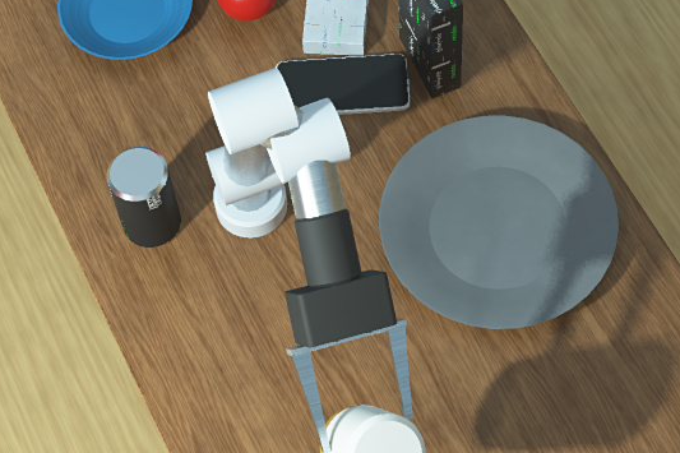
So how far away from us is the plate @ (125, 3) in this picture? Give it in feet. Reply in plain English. Relative to the camera, the plate @ (125, 3) sits at a depth of 7.1 ft.
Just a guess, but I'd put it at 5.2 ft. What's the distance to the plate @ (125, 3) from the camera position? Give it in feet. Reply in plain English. The plate @ (125, 3) sits 7.1 ft from the camera.
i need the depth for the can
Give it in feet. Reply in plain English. Along the camera's viewing axis, the can is 6.2 ft out.
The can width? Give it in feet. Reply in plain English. The width across the can works out to 0.2 ft.
